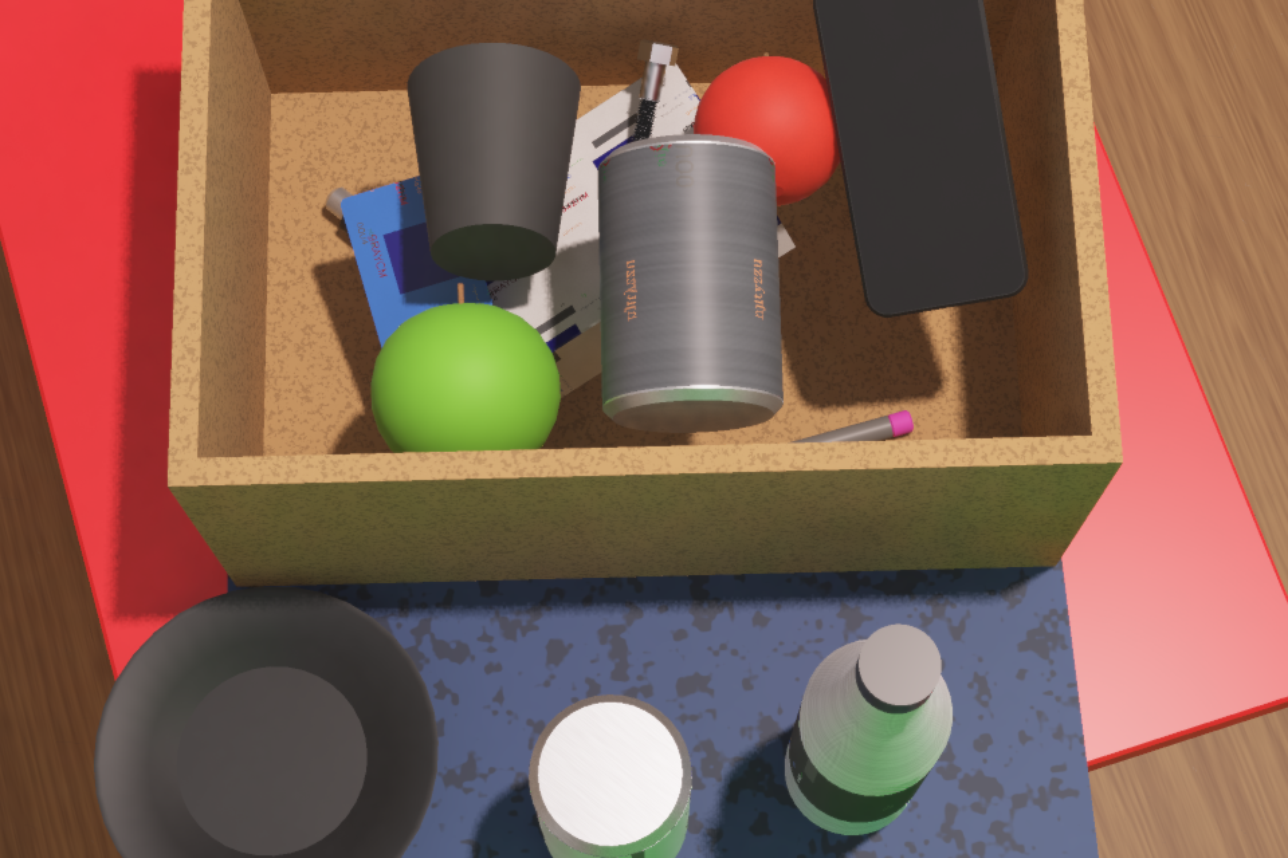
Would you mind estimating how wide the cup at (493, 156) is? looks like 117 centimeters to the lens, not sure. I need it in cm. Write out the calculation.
Distance: about 105.1 cm
Edge pixels: (419, 172), (570, 150)
Size in pixels = sqrt((570 - 419)^2 + (172 - 150)^2) = 153 px
Focal length: about 2450 px
Real size = distance * size in pixels / focal length = 105.1 * 153 / 2450 = 6.6 cm
